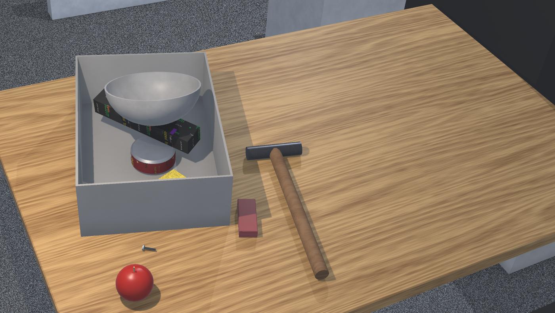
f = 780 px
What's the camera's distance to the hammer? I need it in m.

1.43

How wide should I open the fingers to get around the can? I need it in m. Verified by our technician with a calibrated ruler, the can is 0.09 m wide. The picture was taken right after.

0.09

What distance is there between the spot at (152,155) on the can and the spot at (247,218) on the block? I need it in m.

0.24

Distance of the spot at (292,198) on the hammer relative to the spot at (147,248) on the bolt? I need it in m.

0.29

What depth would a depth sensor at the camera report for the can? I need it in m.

1.53

